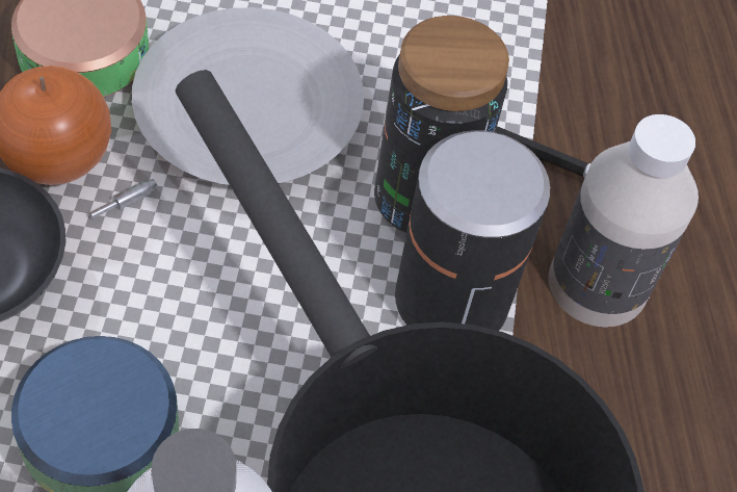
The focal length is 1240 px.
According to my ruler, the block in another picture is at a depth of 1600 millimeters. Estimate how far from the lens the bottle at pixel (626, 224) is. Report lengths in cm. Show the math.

True span: about 5.6 cm
Endpoints: (577, 198), (679, 240)
Span in the image = sqrt((679 - 577)^2 + (240 - 198)^2) = 110 px
Distance from the camera = focal length * true span / span in the image = 1240 * 5.6 / 110 = 63.1 cm
